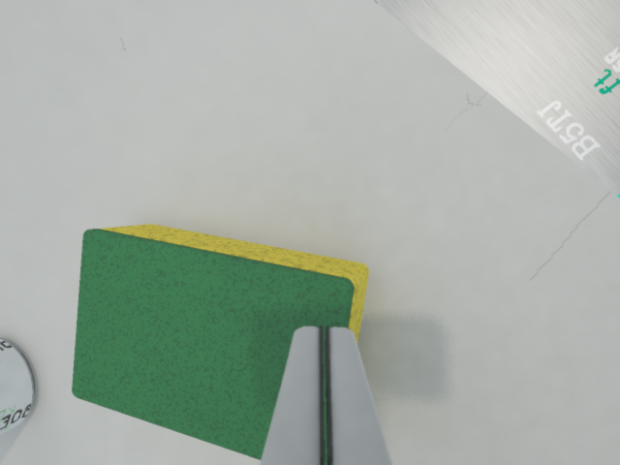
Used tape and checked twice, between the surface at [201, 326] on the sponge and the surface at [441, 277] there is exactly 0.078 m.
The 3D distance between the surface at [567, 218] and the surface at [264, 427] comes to 0.11 m.
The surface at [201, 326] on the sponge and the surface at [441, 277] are 0.078 m apart.
